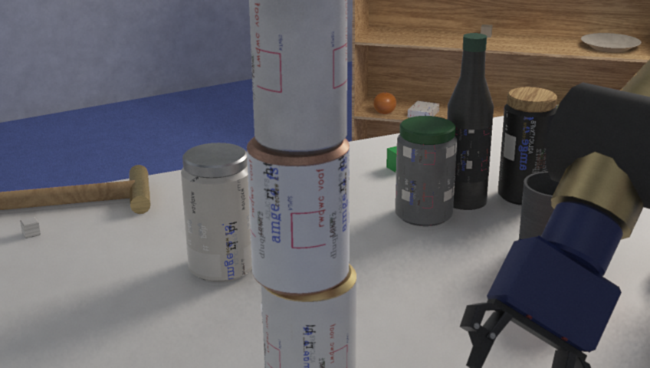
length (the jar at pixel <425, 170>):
0.141 m
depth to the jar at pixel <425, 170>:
1.123 m
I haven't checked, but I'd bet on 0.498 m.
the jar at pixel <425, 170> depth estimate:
1.123 m
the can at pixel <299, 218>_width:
0.072 m
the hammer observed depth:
1.219 m
